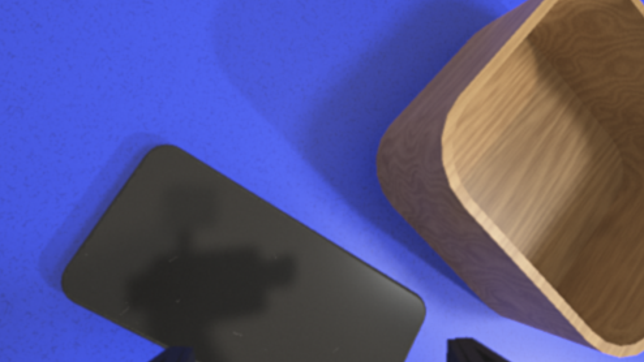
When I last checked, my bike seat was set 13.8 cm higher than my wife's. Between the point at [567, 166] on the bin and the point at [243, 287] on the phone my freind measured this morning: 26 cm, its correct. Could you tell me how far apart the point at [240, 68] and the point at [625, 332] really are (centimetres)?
27.7
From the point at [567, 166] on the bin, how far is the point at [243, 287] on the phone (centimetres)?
26
